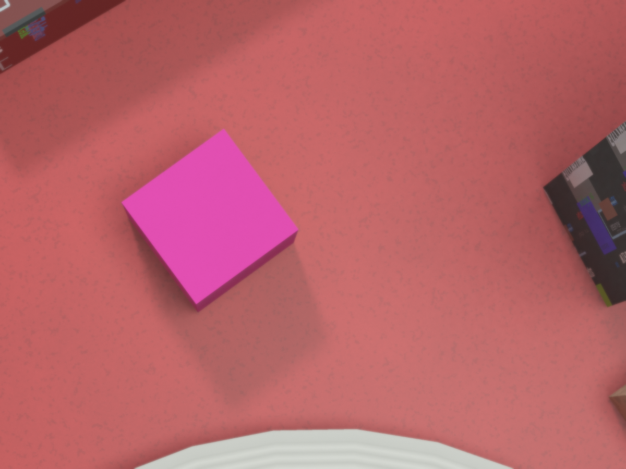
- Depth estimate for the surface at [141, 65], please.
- Roughly 0.538 m.
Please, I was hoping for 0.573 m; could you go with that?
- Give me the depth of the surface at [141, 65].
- Roughly 0.538 m from the viewpoint.
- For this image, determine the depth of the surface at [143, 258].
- Roughly 0.532 m.
